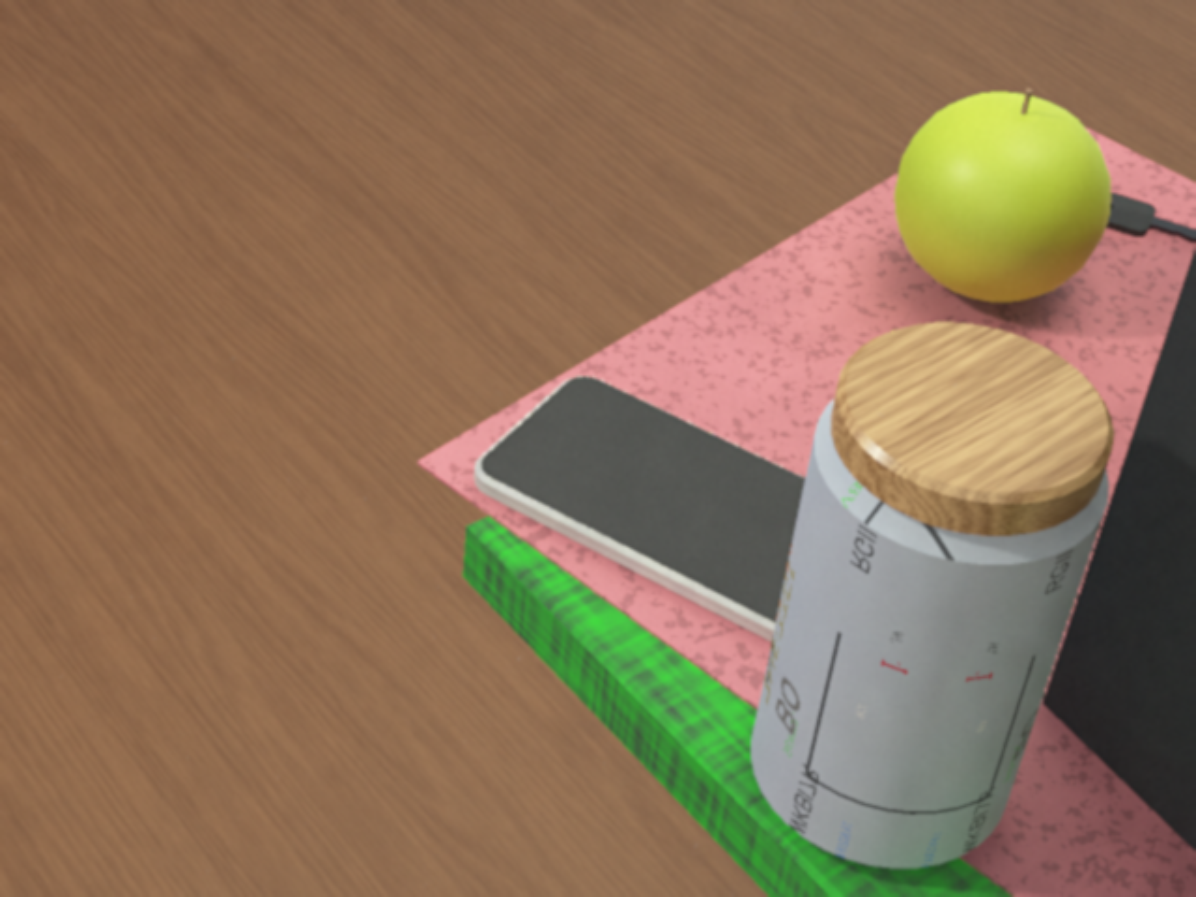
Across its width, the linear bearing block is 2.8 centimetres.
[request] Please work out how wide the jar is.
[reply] The jar has a width of 8 centimetres.
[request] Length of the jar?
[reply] The longest visible dimension of the jar is 16 centimetres.
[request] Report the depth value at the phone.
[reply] The distance between the lens and the phone is 73 centimetres.
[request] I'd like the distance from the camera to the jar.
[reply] The depth of the jar is 55 centimetres.
